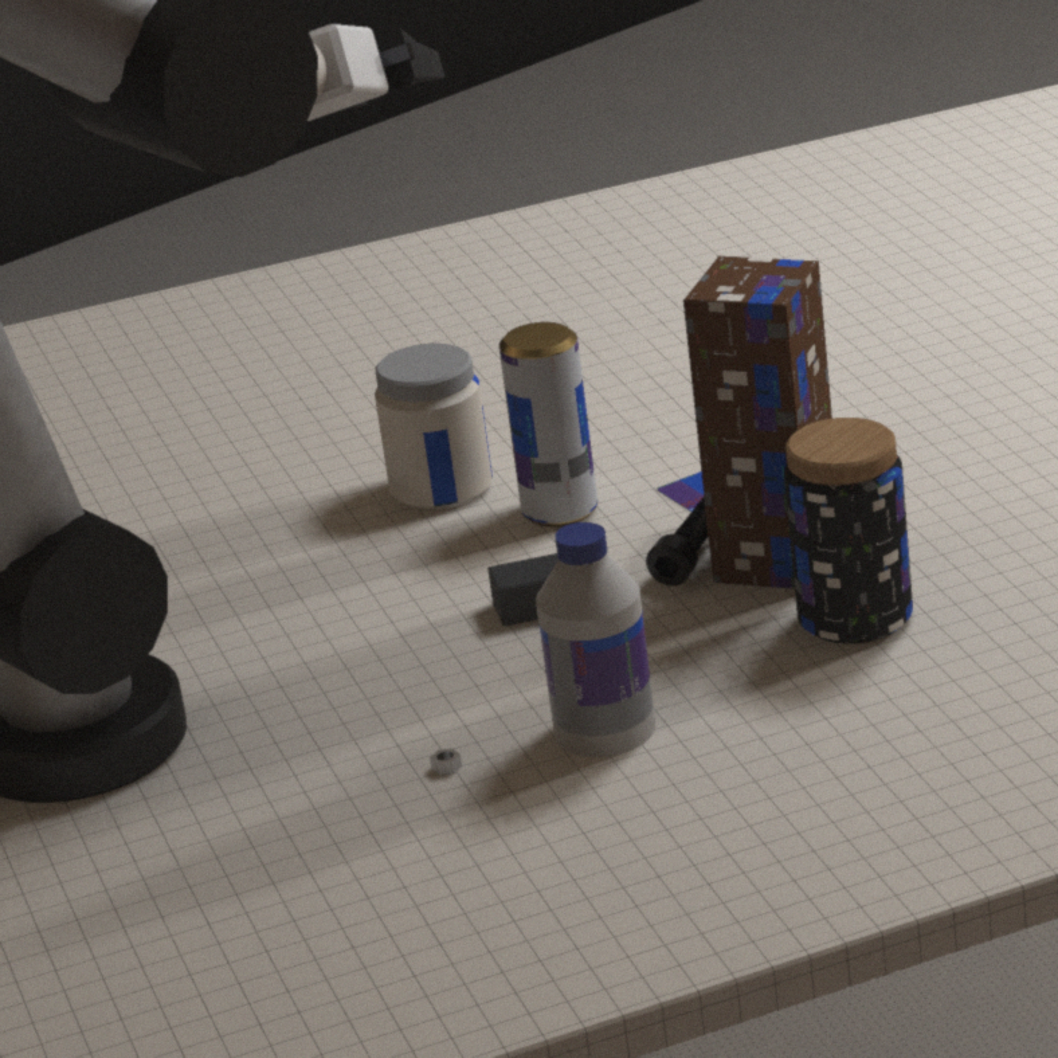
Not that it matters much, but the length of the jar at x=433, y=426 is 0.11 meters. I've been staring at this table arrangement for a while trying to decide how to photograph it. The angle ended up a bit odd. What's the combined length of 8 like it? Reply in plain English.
That would be 0.88 meters.
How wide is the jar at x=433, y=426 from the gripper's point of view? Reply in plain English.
0.07 meters
